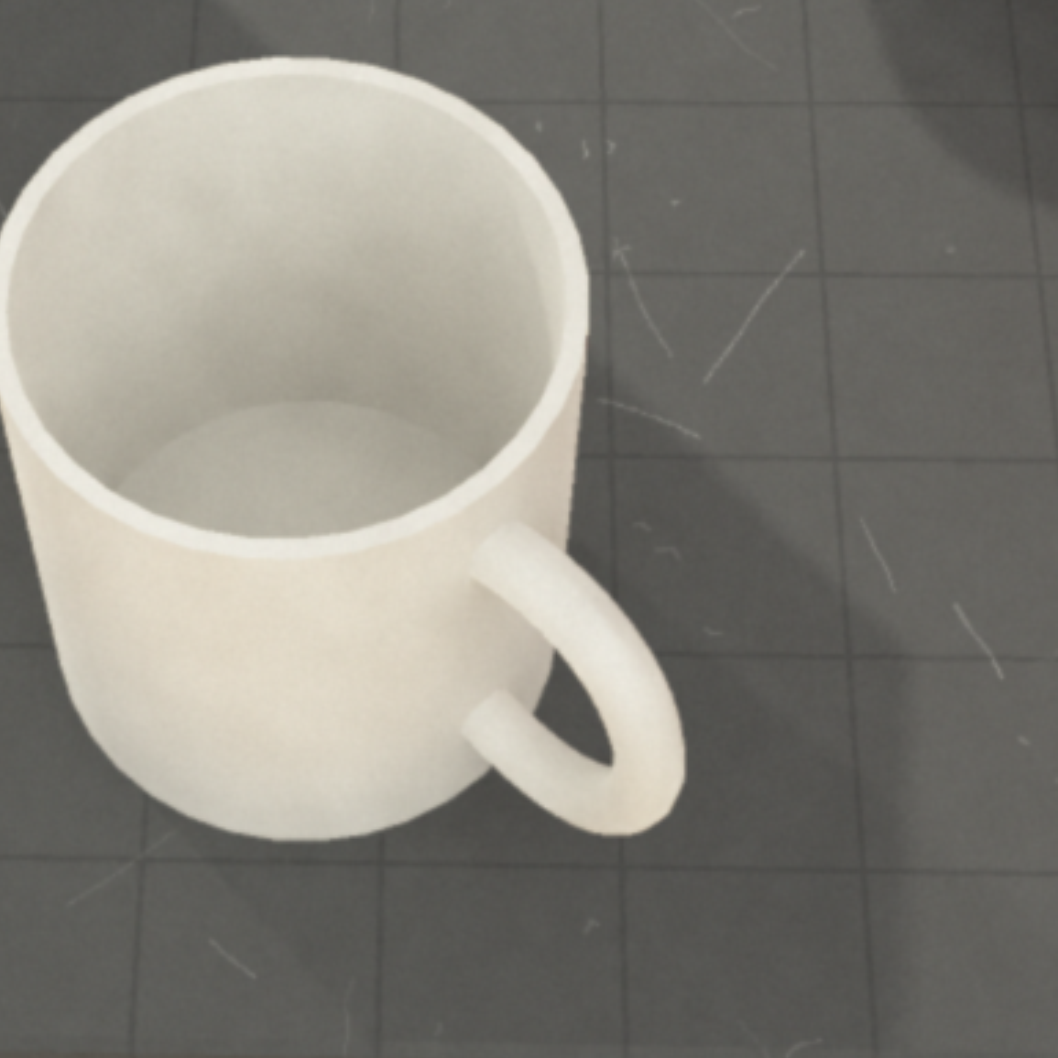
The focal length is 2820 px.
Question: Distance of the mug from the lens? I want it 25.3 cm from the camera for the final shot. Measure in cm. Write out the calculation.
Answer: True span: about 12.1 cm
Opposite edges: (236, 64), (392, 823)
Span in pixels = sqrt((392 - 236)^2 + (823 - 64)^2) = 775 px
Distance = focal length * true span / span in pixels = 2820 * 12.1 / 775 = 44.0 cm
